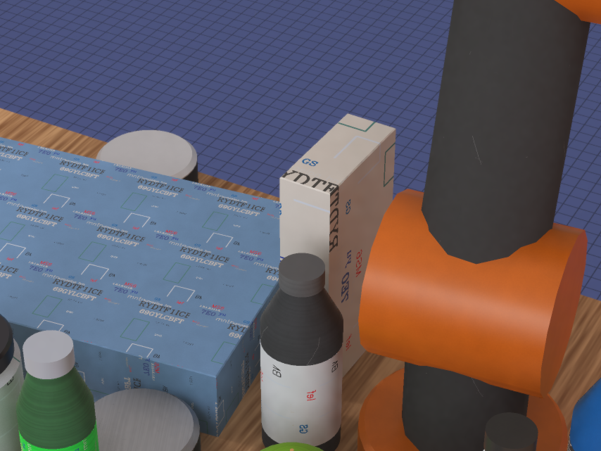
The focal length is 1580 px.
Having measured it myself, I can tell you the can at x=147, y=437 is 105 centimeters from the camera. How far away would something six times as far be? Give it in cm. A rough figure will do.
630
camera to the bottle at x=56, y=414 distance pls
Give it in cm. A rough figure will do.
95
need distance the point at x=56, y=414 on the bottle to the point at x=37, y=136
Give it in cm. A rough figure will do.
51
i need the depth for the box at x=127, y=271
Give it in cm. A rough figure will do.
116
